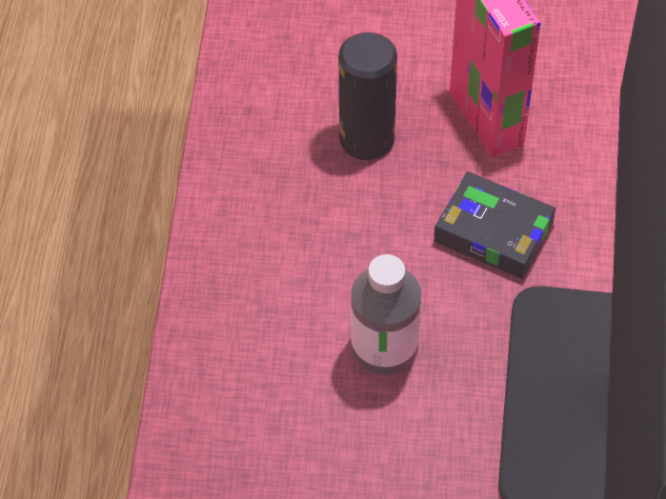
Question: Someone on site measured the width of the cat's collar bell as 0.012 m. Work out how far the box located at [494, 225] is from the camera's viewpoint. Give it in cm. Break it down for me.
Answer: Actual size: about 9.3 cm
Opposite edges: (448, 204), (542, 244)
Size in the image = sqrt((542 - 448)^2 + (244 - 204)^2) = 102 px
Focal length: about 1780 px
Depth = focal length * actual size / size in the image = 1780 * 9.3 / 102 = 162.3 cm
